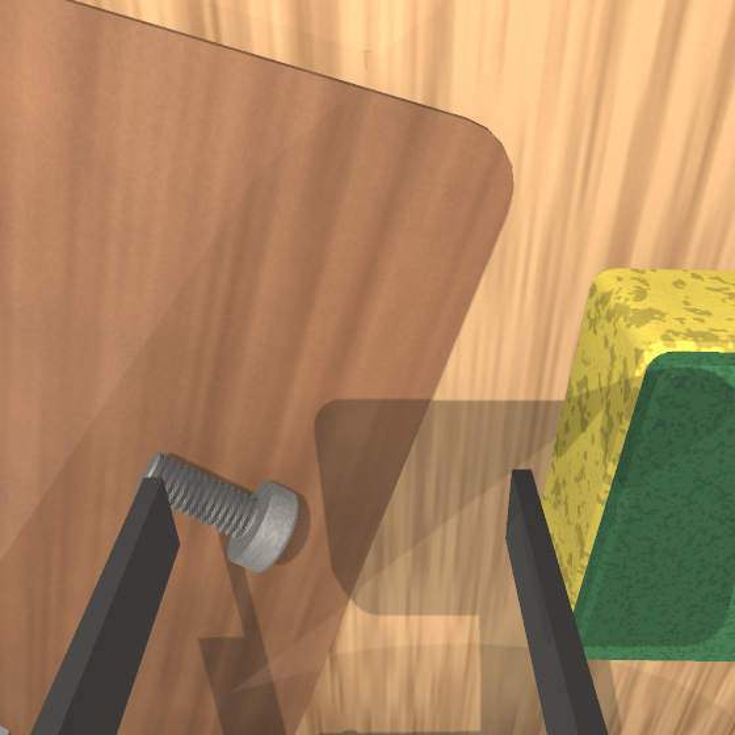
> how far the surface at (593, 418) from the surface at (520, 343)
22 mm
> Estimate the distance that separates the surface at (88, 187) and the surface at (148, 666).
140 mm
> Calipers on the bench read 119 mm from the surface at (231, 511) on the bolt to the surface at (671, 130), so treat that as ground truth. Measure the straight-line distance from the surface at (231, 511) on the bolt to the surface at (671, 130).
119 mm
